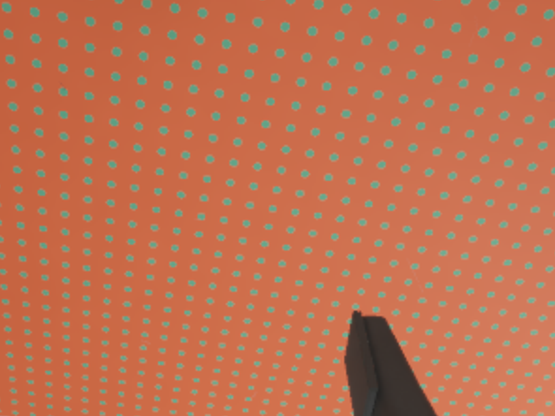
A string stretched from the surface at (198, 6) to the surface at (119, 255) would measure 0.148 m.
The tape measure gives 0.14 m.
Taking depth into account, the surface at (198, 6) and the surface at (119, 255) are 0.14 m apart.
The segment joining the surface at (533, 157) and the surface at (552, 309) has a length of 0.102 m.
